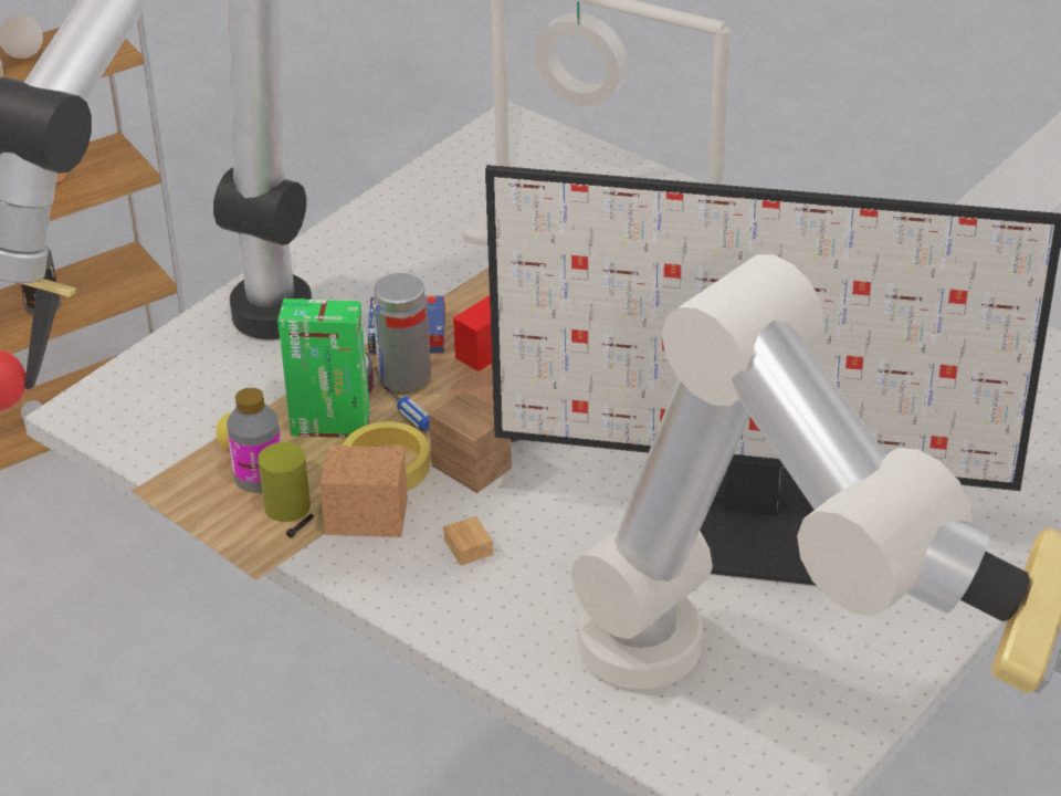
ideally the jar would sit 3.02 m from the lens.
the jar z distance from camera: 2.44 m.
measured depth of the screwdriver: 2.45 m.
